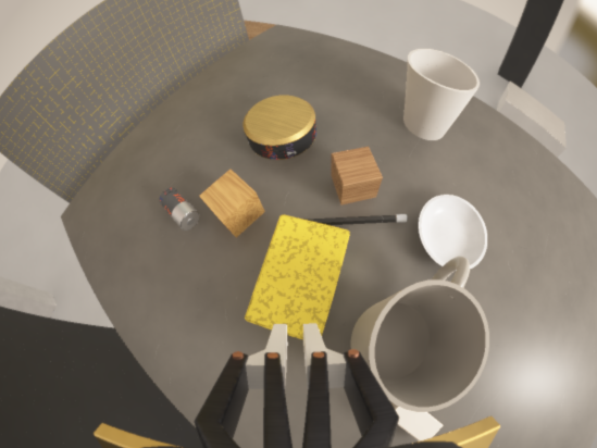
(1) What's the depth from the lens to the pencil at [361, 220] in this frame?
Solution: 24.8 cm
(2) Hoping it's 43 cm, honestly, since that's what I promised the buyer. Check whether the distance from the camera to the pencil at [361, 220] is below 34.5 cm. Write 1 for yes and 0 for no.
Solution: 1
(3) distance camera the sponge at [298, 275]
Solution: 20 cm
